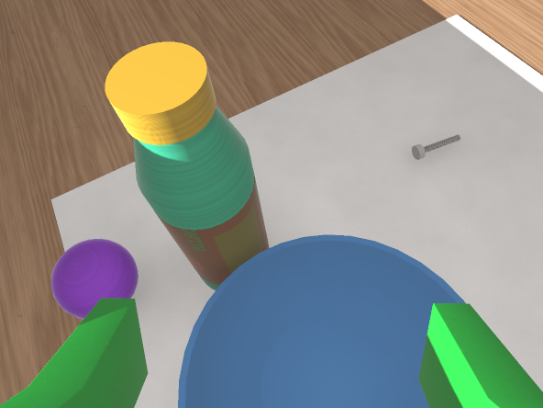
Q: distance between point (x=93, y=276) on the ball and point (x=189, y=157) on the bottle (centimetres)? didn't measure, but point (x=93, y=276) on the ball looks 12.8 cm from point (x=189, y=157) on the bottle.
10.3

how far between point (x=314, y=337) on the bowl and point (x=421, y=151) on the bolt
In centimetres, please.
13.5

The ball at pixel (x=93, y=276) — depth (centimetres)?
18.7

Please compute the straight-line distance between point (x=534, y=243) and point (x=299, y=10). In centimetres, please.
26.5

